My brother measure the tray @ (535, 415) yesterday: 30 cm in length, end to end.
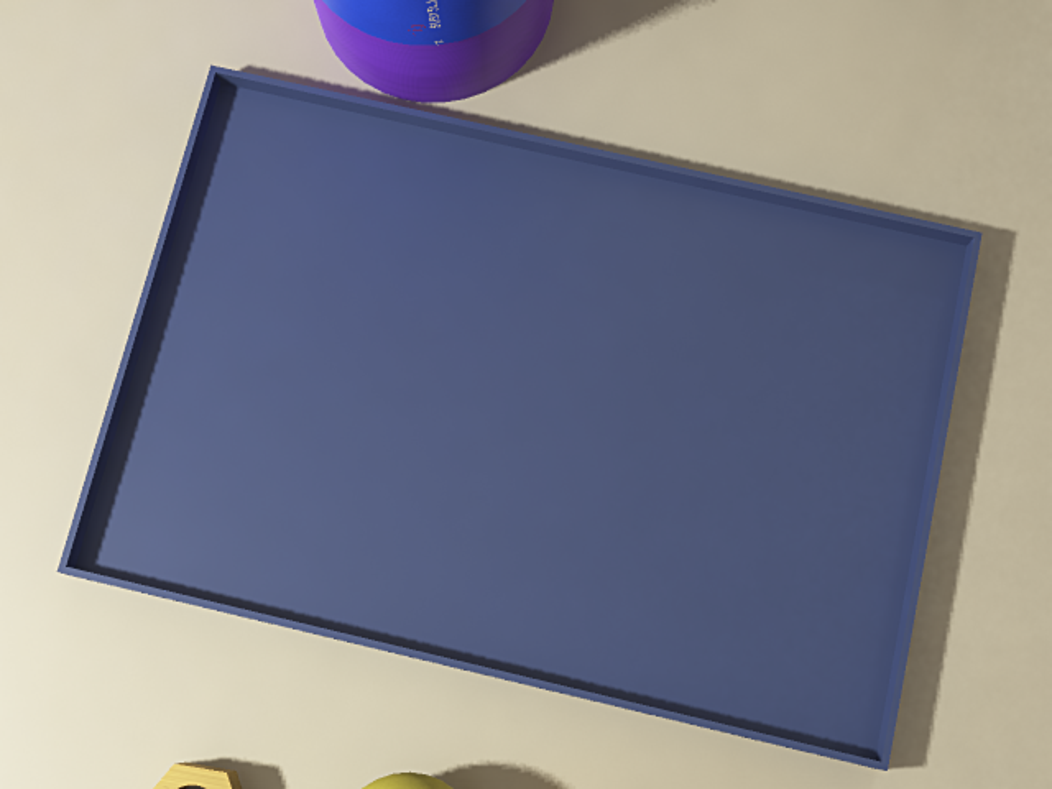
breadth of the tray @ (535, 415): 20 cm
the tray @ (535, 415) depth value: 53.6 cm
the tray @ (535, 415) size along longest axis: 30 cm
